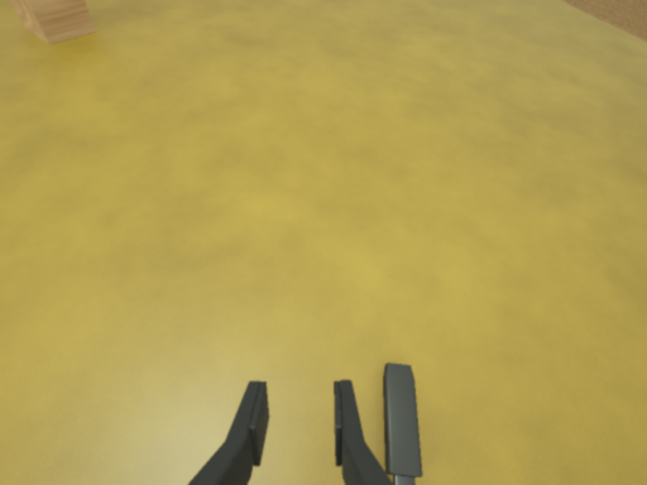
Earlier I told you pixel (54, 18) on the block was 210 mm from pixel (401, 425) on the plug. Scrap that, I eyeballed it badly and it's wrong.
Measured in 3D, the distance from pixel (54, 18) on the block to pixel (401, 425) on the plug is 419 mm.
